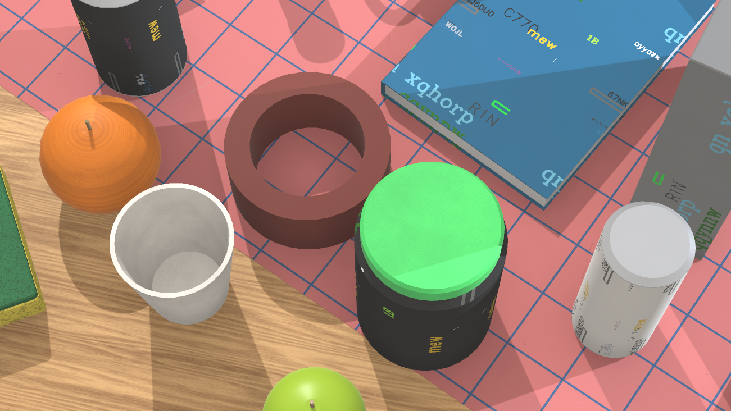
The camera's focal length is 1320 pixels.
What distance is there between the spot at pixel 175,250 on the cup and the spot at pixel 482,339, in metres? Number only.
0.212

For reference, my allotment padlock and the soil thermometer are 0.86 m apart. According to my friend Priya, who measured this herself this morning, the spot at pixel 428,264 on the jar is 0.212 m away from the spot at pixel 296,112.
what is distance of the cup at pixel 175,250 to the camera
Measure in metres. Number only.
0.885

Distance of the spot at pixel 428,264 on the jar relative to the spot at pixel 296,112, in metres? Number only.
0.212

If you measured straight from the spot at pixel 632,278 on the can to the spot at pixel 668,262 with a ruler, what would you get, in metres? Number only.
0.022

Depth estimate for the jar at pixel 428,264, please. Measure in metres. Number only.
0.74

